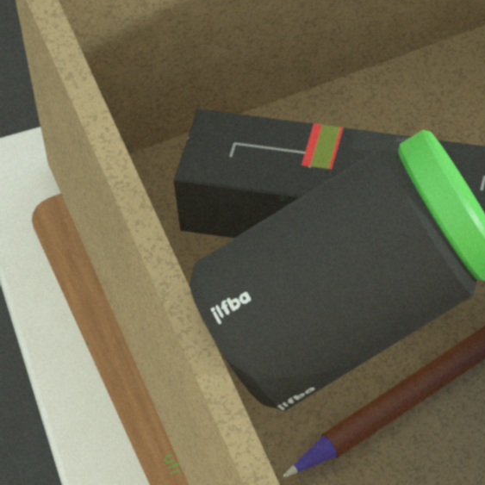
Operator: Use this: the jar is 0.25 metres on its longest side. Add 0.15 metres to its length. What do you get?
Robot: 0.4 metres.
